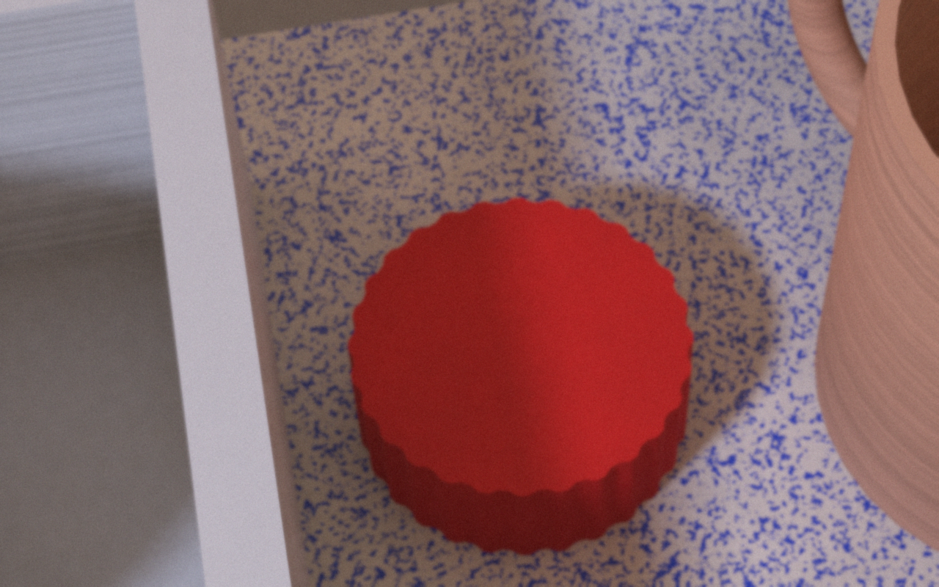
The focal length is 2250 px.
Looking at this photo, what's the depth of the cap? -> ~38.9cm
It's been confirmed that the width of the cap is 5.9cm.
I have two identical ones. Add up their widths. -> 11.8cm
